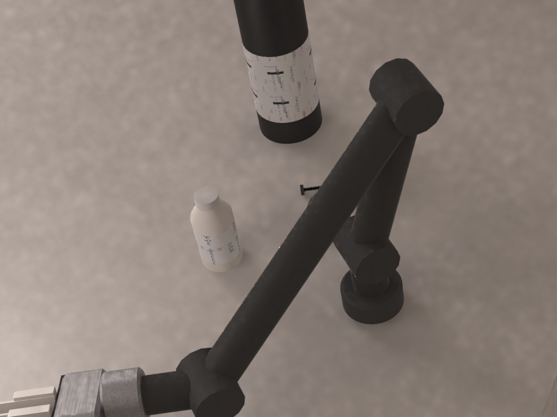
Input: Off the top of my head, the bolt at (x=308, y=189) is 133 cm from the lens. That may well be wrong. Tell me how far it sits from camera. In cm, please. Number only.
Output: 164
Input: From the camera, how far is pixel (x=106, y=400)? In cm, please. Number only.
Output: 130
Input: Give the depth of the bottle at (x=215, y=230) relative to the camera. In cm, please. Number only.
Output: 152
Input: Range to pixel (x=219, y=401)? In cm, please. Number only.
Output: 130
